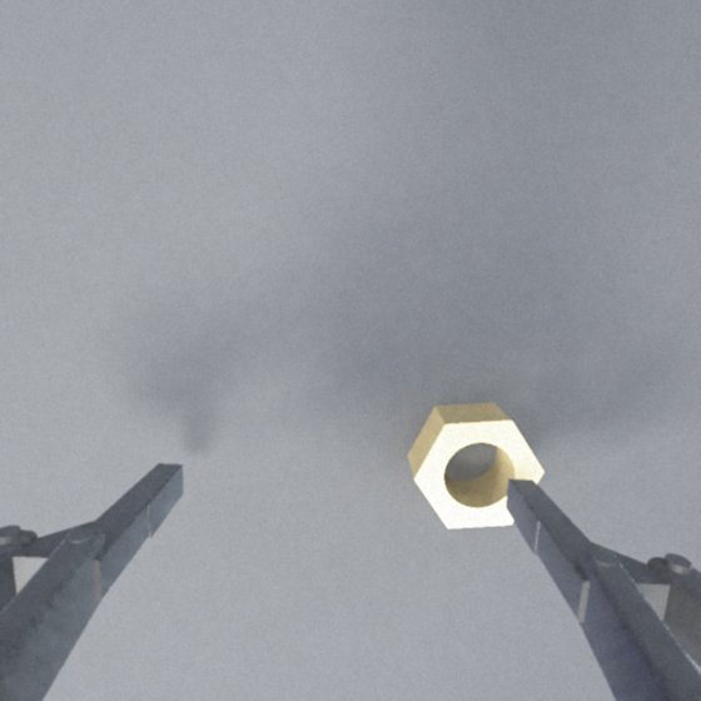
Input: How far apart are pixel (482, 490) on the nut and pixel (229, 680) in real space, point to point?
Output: Approx. 115 mm.
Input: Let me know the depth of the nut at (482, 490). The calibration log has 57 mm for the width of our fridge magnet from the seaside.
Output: Approx. 147 mm.
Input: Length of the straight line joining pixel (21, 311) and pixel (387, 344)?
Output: Approx. 111 mm.
